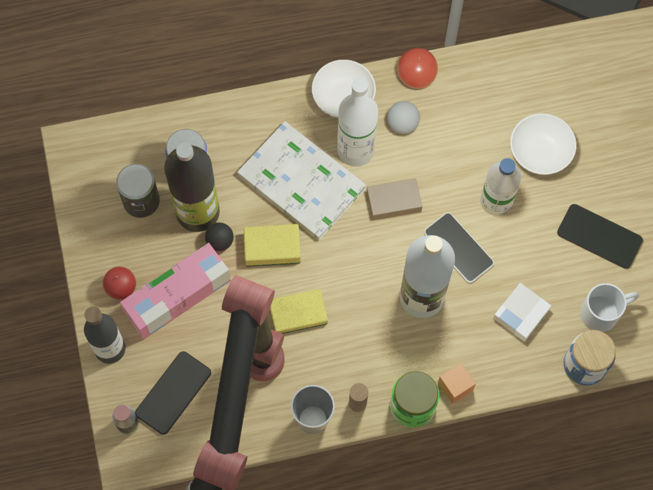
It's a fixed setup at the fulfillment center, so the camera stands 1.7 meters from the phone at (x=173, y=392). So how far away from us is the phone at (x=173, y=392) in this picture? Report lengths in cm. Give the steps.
Distance from the camera: about 170.0 cm (as stated)
There's nothing to calculate: the depth is 170.0 cm.
